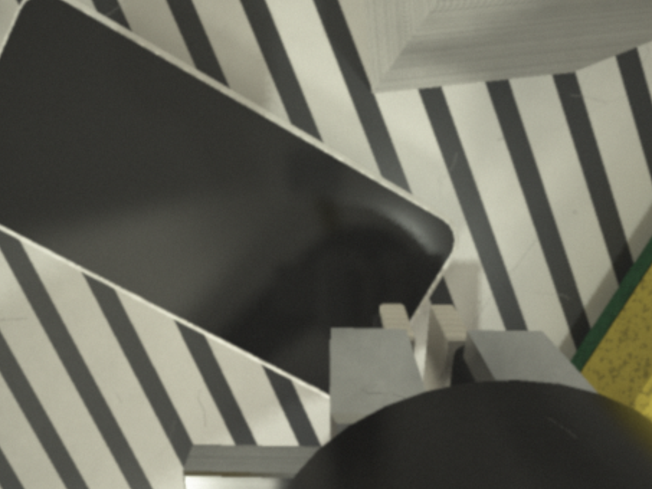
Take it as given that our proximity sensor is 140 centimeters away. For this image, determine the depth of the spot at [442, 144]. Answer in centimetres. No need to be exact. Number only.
14
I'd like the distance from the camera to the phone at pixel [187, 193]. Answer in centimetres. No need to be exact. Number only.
13
